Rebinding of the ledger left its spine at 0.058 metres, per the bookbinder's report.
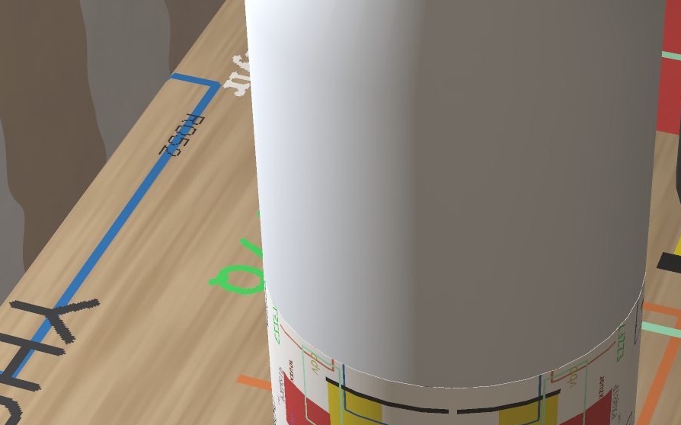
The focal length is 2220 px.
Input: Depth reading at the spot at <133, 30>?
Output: Roughly 1.511 metres.
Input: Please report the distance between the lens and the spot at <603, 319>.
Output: Roughly 0.484 metres.
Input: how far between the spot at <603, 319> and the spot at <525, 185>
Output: Roughly 0.052 metres.
